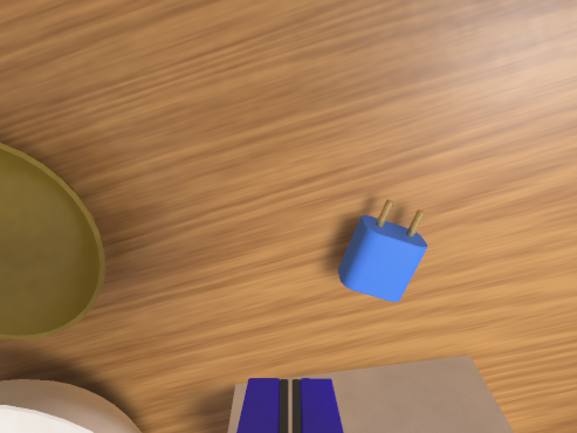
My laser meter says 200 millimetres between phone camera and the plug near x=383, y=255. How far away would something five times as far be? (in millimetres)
1000 mm.
